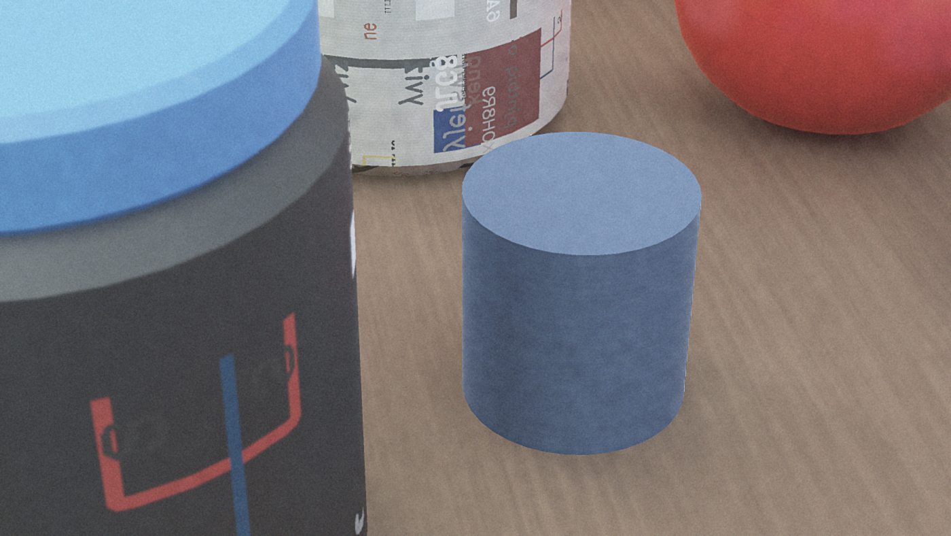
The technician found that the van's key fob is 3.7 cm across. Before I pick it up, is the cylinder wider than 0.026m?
Yes

